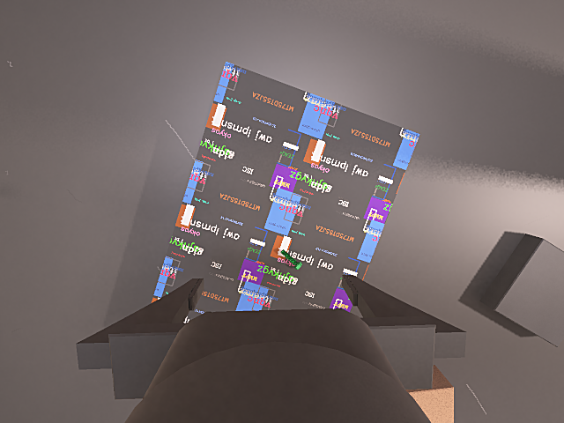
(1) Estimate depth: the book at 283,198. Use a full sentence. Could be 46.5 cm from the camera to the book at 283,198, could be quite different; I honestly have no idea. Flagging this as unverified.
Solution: The depth of the book at 283,198 is 27.1 cm.
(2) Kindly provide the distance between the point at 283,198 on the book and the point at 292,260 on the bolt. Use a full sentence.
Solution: From the point at 283,198 on the book to the point at 292,260 on the bolt it is 5.1 cm.
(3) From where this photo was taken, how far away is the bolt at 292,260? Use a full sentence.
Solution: The bolt at 292,260 has a depth from the camera of 27.5 cm.
